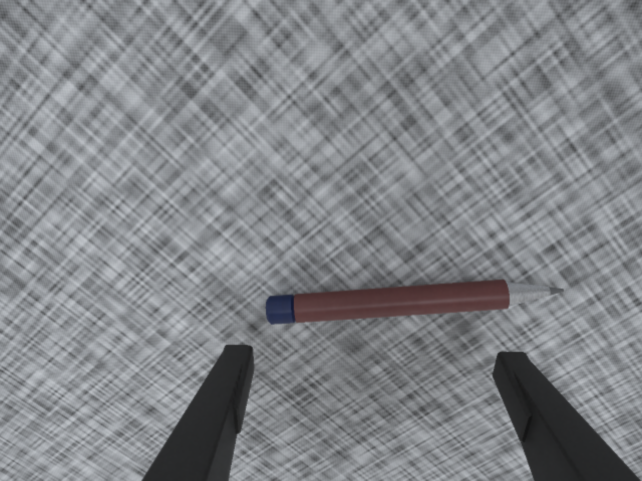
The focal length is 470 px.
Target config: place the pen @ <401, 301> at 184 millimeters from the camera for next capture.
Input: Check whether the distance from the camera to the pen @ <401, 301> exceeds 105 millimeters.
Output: Yes.
